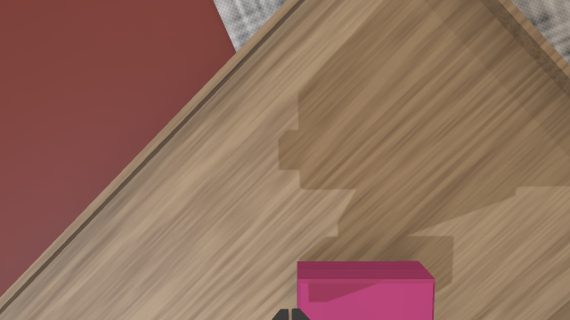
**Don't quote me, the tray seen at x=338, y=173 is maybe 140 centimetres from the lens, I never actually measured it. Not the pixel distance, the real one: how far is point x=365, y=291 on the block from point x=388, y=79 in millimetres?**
89 mm

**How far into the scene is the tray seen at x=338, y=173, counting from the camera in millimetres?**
159 mm

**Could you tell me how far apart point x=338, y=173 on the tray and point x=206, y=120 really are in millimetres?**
63 mm

